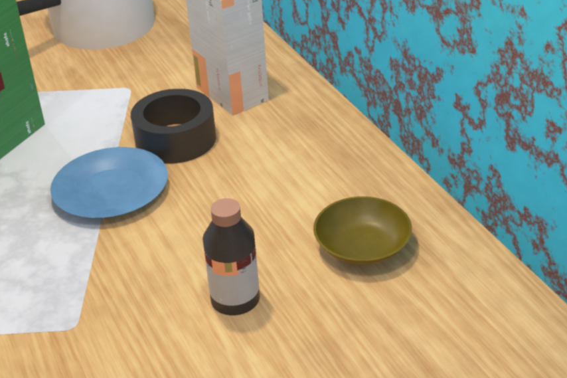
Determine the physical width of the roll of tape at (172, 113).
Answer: 10.4cm
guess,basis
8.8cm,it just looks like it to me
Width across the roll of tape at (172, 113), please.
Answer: 10.4cm
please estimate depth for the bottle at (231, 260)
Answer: 96cm
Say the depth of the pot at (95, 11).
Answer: 144.9cm
